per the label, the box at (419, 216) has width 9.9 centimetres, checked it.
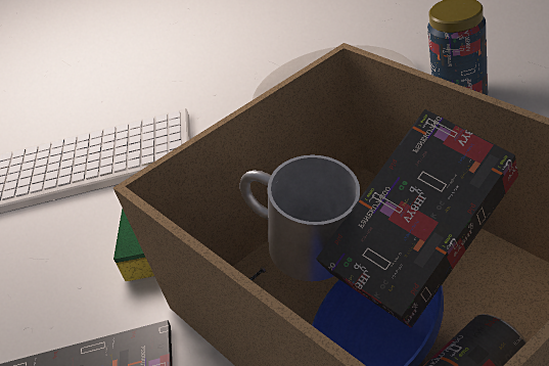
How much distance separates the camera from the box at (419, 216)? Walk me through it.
Actual size = 9.9 cm (as stated)
Opposite edges: (373, 179), (468, 246)
Apparent size = √((468 - 373)² + (246 - 179)²) = 116 px
Focal length ≈ 740 px
Distance = focal length × actual size / apparent size = 740 × 9.9 / 116 = 63.2 cm
